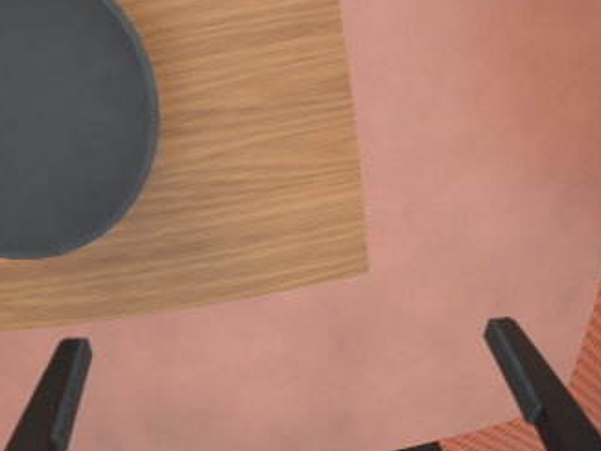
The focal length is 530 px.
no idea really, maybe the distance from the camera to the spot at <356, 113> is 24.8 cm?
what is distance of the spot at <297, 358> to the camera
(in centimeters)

Approximately 26.3 cm

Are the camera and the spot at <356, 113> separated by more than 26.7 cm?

No

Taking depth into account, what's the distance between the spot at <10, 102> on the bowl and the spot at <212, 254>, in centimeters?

Approximately 10.5 cm

